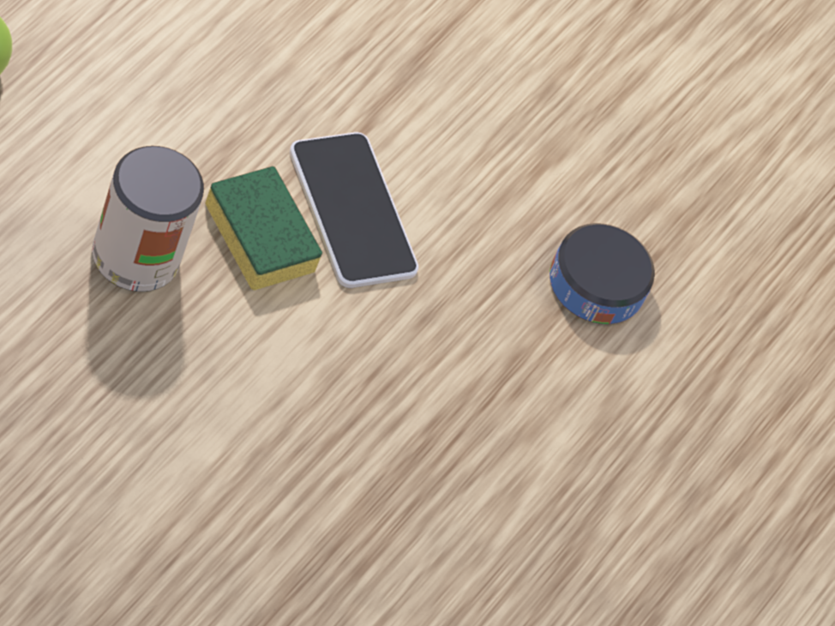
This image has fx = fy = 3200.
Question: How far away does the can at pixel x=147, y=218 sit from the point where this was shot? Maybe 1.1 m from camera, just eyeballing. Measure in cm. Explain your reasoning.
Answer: Actual size ≈ 12.5 cm
Endpoints: (123, 288), (170, 148)
Size in pixels = √((170 − 123)² + (288 − 148)²) = 148 px
Depth = focal length × actual size ÷ size in pixels = 3200 × 12.5 ÷ 148 = 270.3 cm
